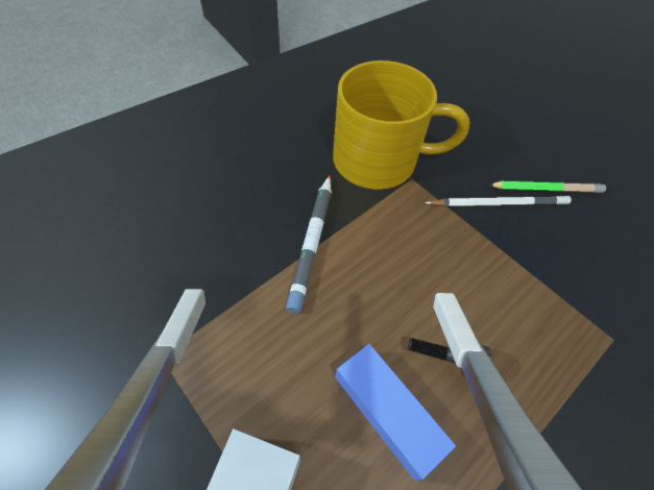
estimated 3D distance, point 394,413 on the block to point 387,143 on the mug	20.3 cm
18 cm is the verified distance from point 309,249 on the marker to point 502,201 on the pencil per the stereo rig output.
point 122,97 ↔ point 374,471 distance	198.9 cm
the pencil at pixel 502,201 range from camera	35.7 cm
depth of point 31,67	188 cm
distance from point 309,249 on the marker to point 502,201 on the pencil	18 cm
